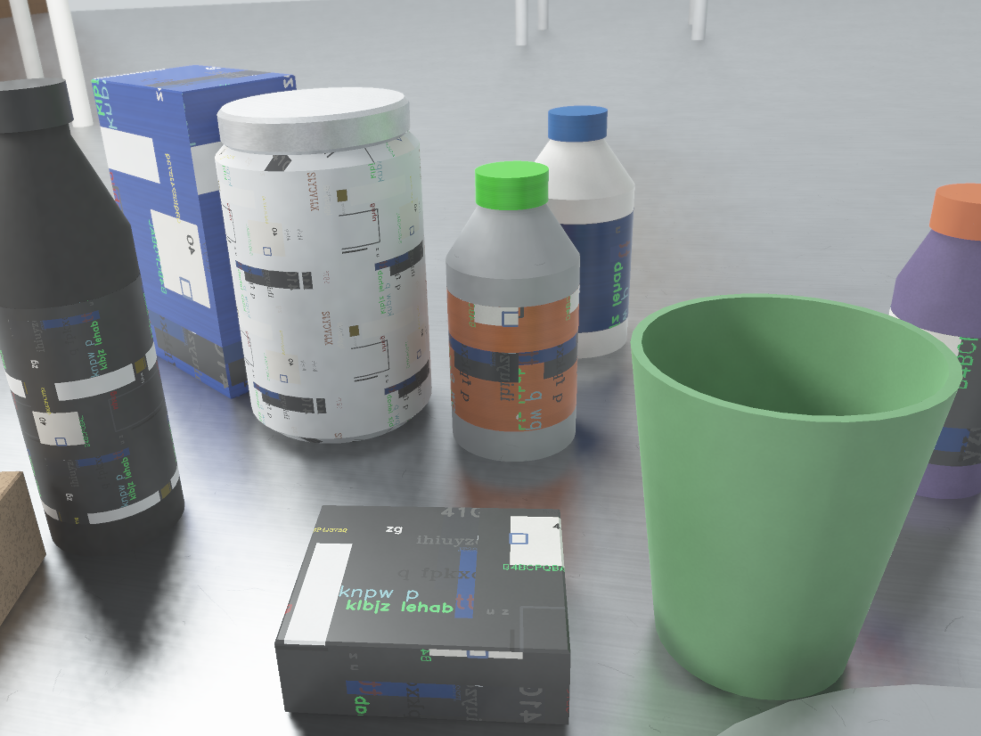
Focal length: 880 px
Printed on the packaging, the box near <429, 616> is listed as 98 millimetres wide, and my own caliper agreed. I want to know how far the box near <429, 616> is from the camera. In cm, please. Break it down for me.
Actual size = 9.8 cm, as given
Endpoints: (285, 611), (567, 616)
Size in the image = sqrt((567 - 285)^2 + (616 - 611)^2) = 282 px
Distance from the camera = focal length * actual size / size in the image = 880 * 9.8 / 282 = 30.6 cm
